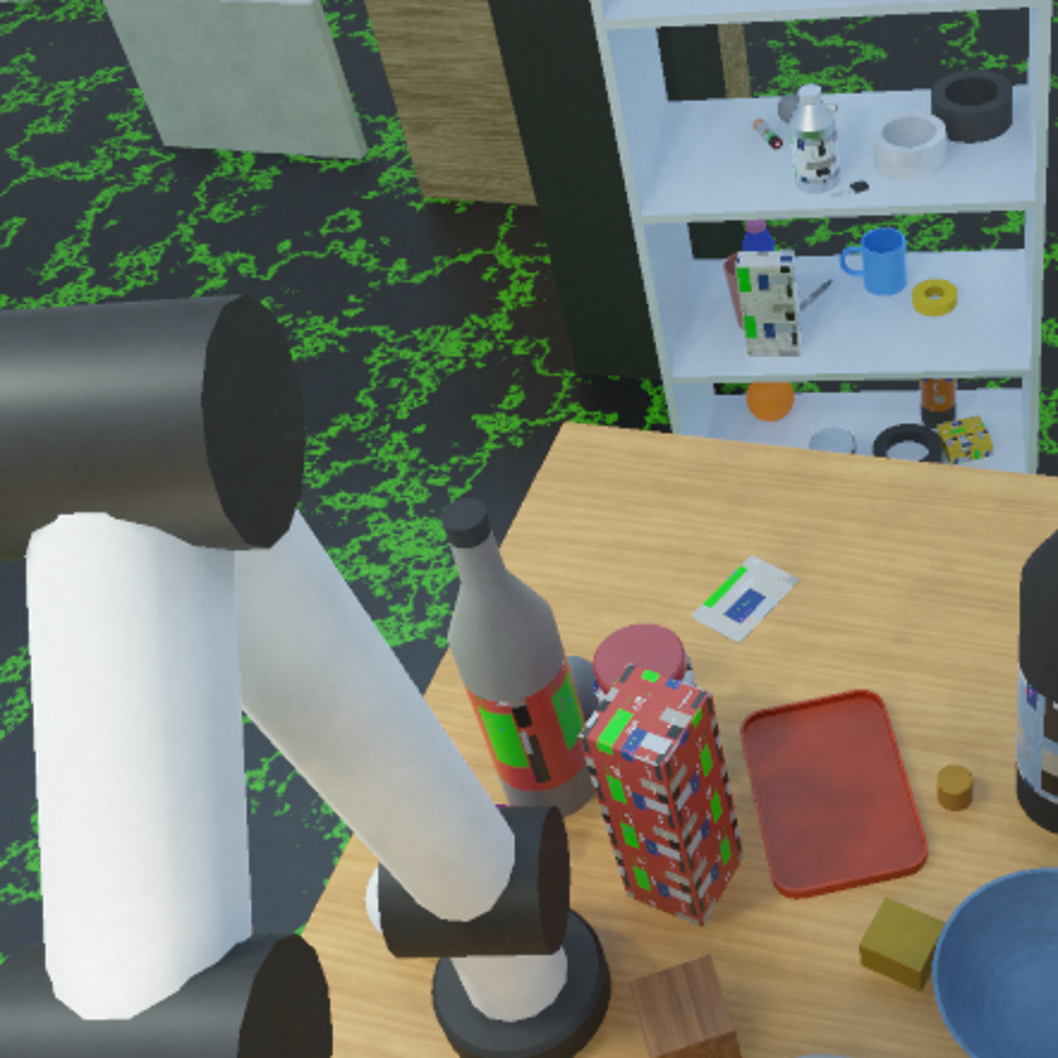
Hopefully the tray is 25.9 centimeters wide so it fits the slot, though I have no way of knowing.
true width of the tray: 11.7 centimeters
